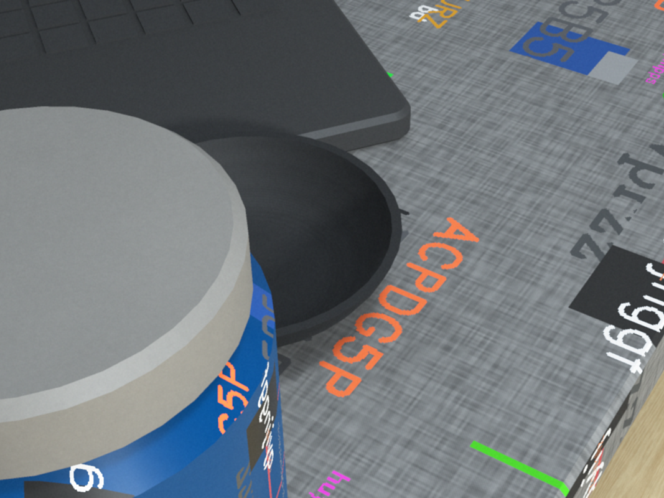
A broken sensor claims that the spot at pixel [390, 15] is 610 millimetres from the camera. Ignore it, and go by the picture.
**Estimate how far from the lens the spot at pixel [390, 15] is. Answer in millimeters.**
486 millimetres

